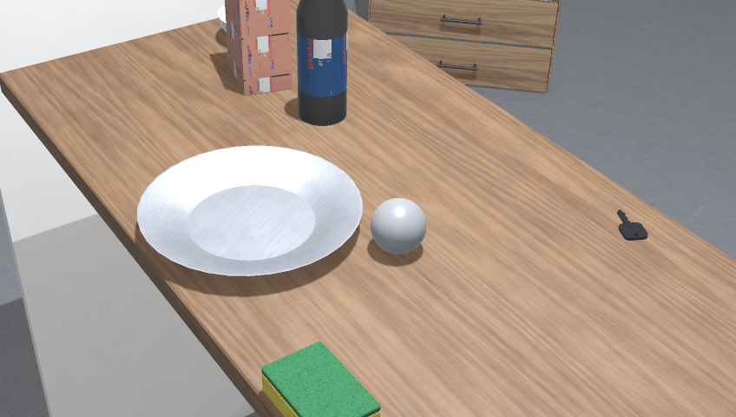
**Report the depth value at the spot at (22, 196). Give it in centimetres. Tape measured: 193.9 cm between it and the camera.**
193.9

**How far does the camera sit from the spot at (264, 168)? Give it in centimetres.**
142.4

